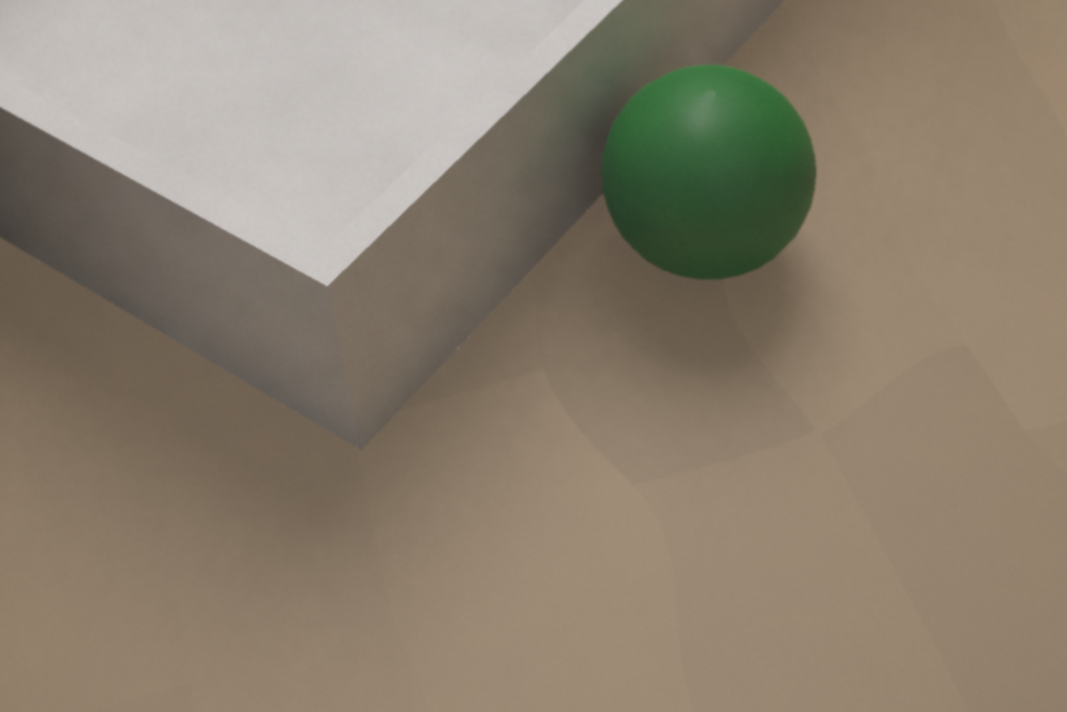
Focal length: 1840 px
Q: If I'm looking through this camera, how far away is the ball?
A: 32 cm.
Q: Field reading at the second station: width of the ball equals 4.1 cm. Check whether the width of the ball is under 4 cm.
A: No.
